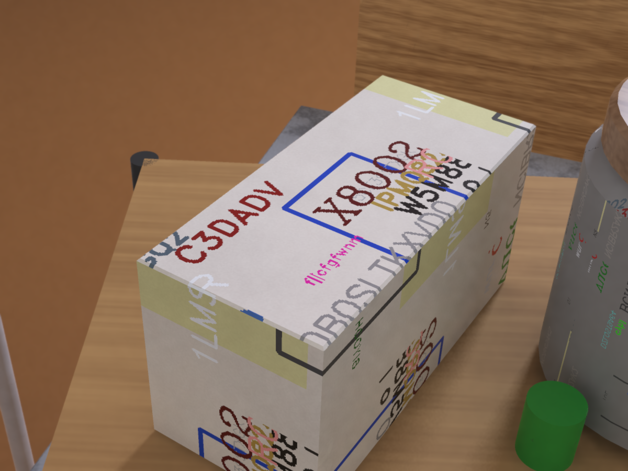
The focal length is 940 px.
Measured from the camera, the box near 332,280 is 10.2 in away.
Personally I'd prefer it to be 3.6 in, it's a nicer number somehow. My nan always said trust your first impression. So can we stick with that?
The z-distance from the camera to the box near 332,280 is 10.2 in.
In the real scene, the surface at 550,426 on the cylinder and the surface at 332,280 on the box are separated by 3.4 in, point to point.
